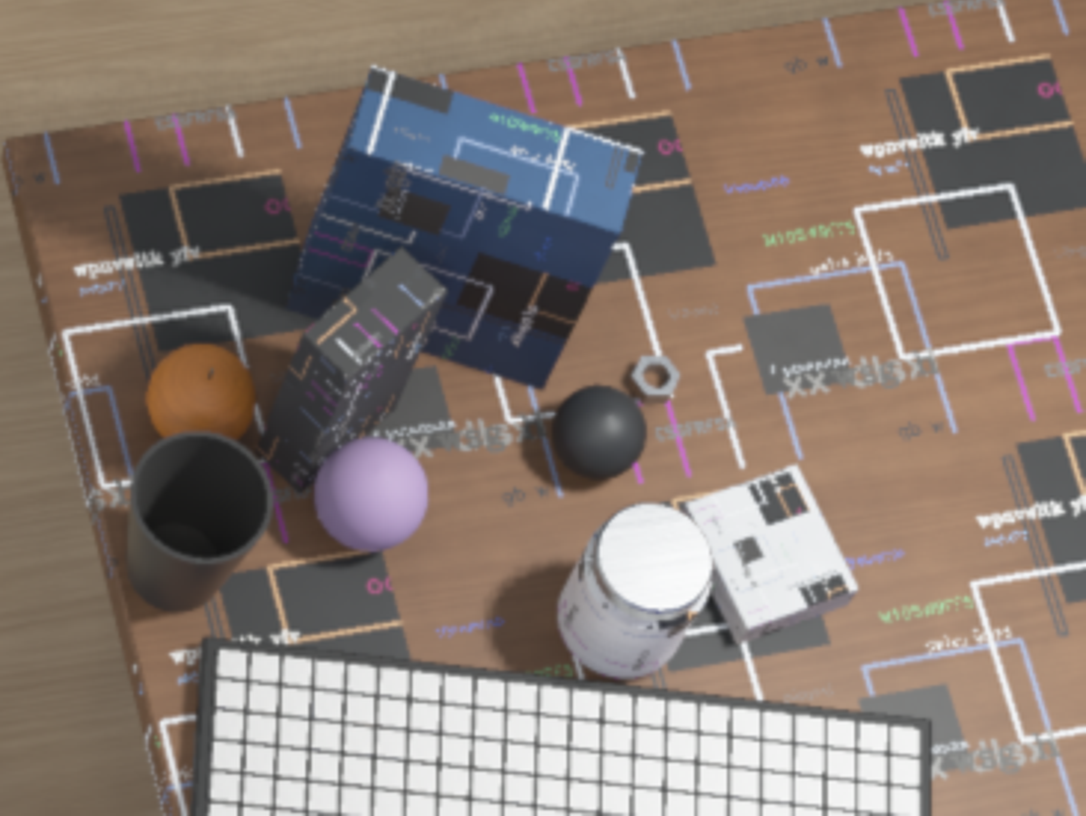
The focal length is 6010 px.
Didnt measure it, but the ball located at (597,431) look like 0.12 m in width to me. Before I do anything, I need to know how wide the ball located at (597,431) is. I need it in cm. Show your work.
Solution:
Distance ≈ 354.9 cm
Edges: (553, 433), (645, 433)
Apparent size = 645 − 553 = 92 px
True size = distance × apparent size ÷ focal length = 354.9 × 92 ÷ 6010 = 5.4 cm
